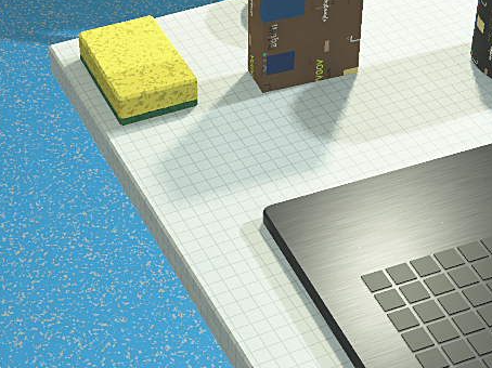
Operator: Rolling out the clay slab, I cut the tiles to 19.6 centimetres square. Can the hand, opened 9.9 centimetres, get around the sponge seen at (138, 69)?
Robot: Yes
